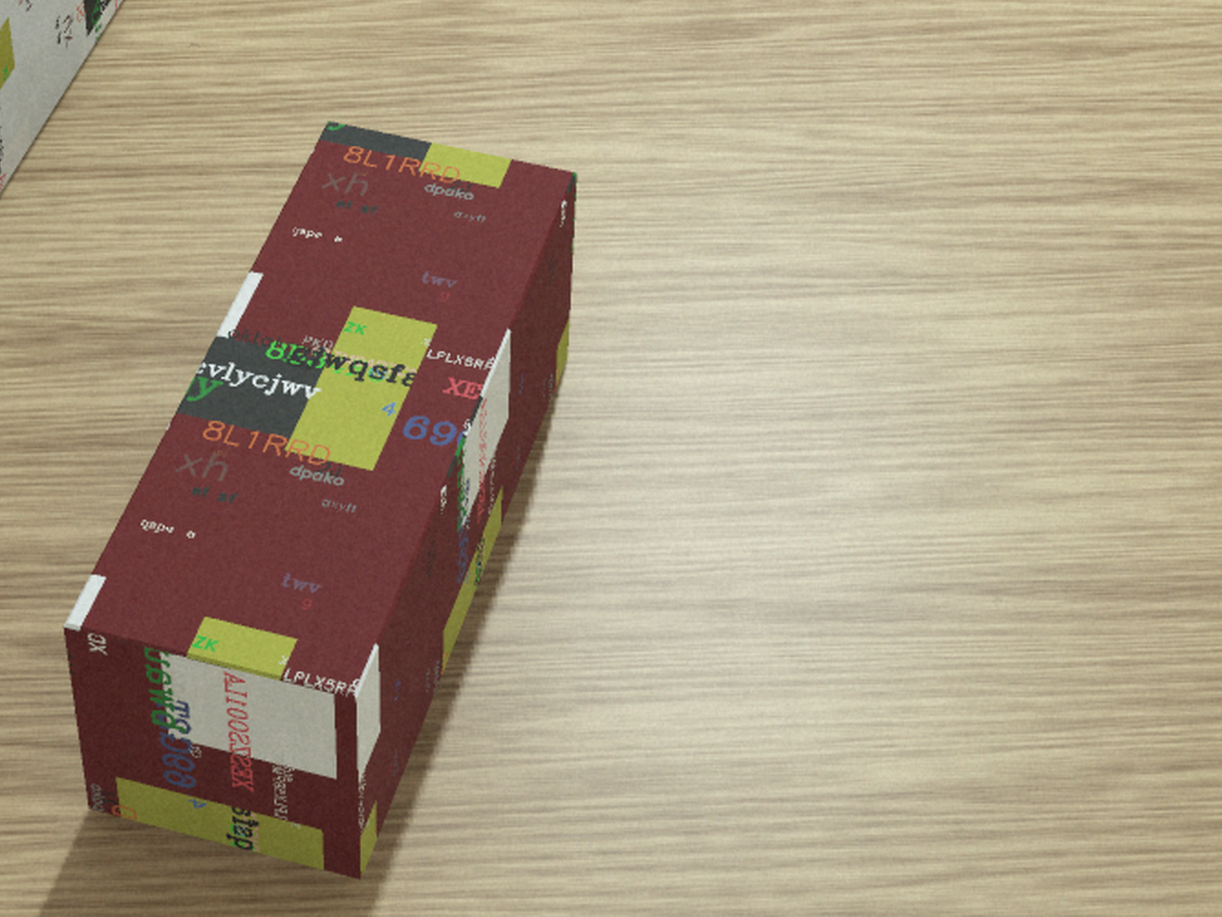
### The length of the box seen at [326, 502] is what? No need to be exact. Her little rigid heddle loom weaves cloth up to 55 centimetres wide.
roughly 20 centimetres

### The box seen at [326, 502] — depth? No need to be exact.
roughly 70 centimetres

